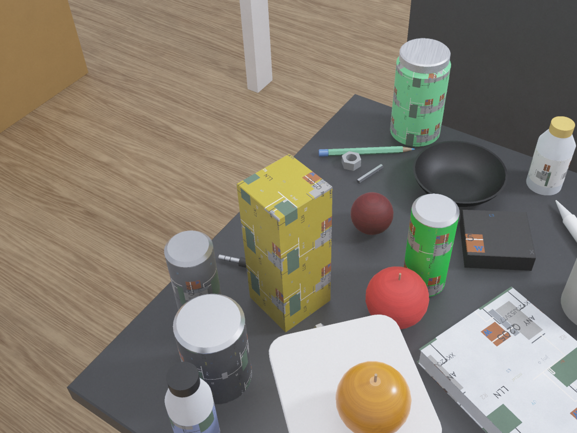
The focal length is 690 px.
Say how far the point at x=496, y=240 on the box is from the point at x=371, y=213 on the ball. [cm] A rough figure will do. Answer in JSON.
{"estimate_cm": 16}
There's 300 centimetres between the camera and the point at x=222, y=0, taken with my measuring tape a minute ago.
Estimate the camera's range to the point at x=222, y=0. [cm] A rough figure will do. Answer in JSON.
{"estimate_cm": 300}
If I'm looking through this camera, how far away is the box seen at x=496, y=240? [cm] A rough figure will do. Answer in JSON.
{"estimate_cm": 88}
